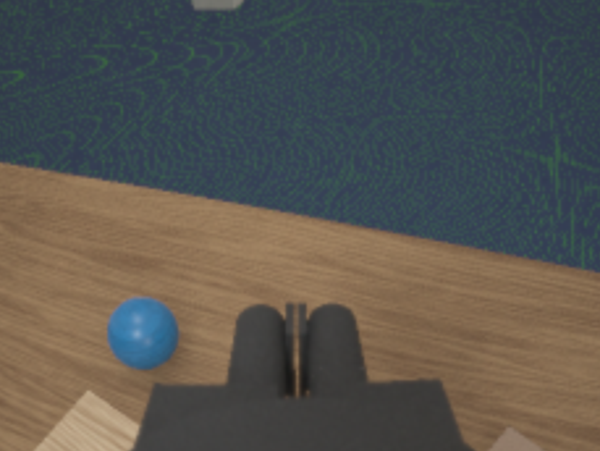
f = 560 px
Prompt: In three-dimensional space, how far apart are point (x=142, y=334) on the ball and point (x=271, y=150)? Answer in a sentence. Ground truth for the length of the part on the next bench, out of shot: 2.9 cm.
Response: Measured point to point, point (x=142, y=334) on the ball and point (x=271, y=150) are 171 cm apart.

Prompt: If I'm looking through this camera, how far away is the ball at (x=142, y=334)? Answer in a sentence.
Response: The ball at (x=142, y=334) has a depth from the camera of 38.8 cm.

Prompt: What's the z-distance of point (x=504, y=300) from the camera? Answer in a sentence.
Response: Along the camera's viewing axis, point (x=504, y=300) is 44.2 cm out.

